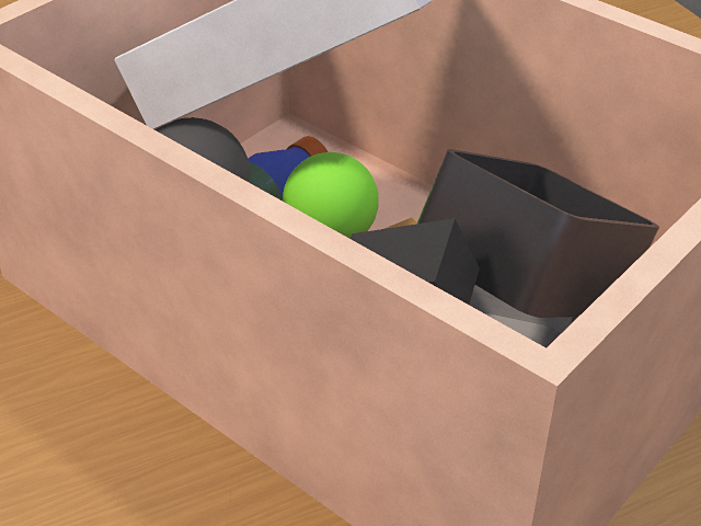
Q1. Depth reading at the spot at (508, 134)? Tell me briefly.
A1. Roughly 72.6 centimeters.

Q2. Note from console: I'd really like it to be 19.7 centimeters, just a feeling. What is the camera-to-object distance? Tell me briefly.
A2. Looks like 72.6 centimeters.

